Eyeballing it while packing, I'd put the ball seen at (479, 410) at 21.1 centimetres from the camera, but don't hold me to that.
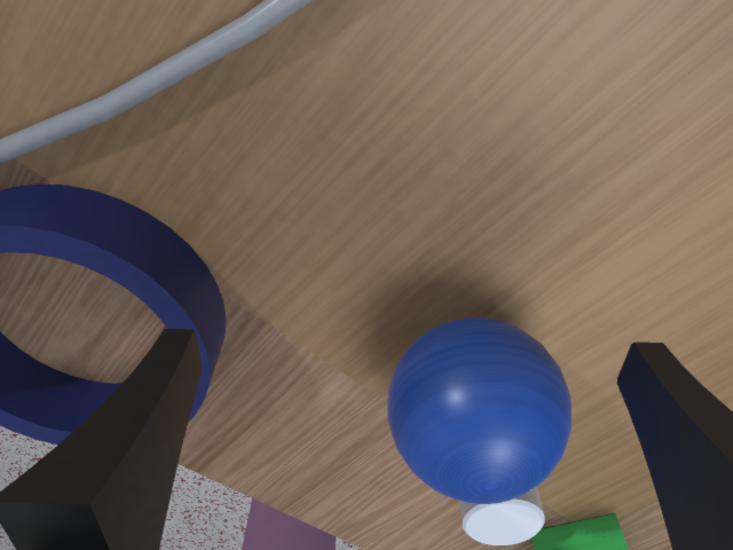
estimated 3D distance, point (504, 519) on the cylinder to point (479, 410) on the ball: 9.9 centimetres
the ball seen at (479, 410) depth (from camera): 15.4 centimetres
